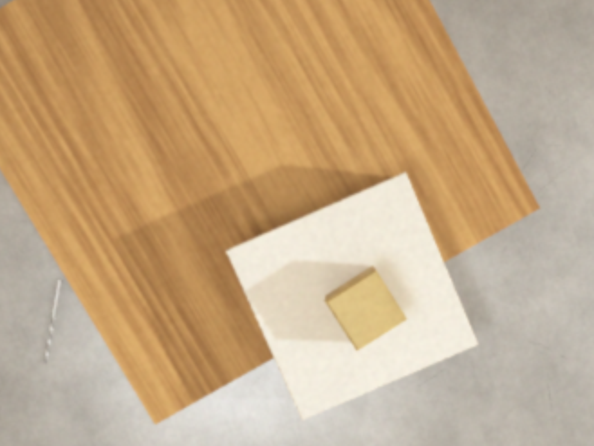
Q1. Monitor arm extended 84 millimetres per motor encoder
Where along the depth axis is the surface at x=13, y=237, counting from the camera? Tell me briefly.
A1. About 484 millimetres from the camera.

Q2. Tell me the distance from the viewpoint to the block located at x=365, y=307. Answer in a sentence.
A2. That's 389 millimetres.

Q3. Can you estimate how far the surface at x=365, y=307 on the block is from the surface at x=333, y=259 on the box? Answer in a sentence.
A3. It's about 43 millimetres.

